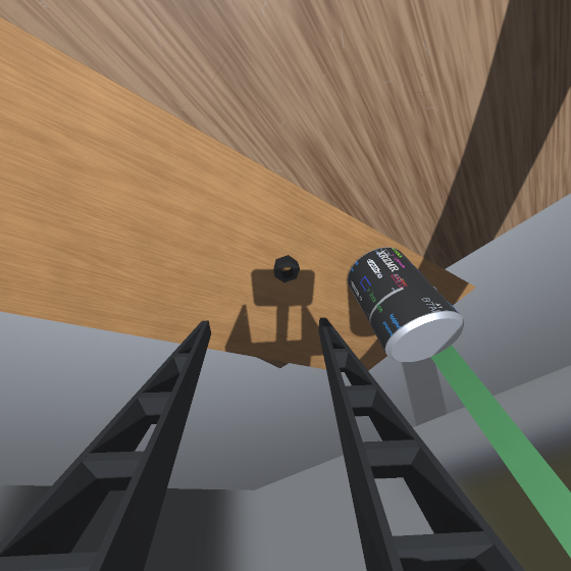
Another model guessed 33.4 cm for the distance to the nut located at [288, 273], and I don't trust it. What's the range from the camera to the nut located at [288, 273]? In camera coordinates, the nut located at [288, 273] has a depth of 27.8 cm.
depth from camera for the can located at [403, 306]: The depth at the can located at [403, 306] is 21.6 cm.
